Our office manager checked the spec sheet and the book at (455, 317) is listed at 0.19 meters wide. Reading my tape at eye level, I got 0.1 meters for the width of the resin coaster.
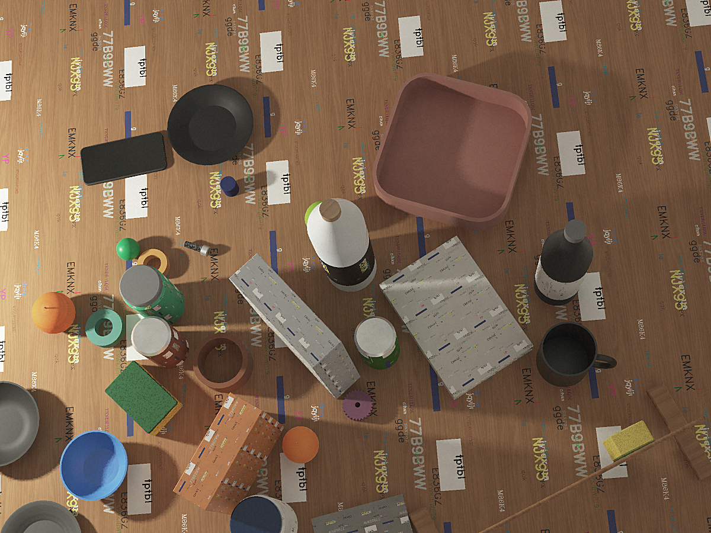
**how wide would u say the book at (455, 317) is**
0.19 meters

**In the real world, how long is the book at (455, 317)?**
0.28 meters

